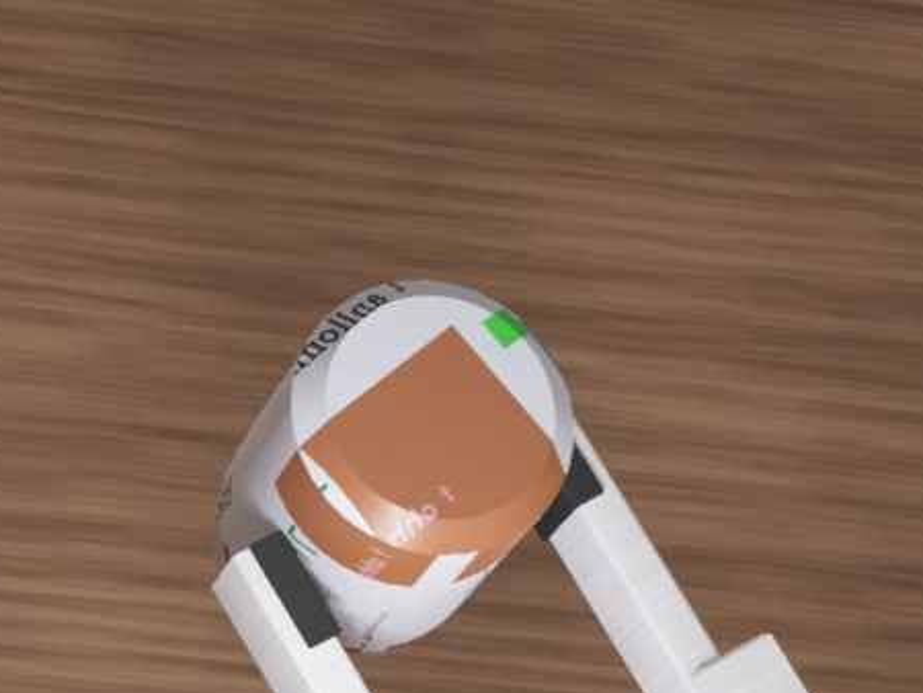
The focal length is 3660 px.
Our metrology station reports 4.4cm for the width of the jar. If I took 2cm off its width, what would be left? 2.4cm.
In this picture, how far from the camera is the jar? 56.5cm.
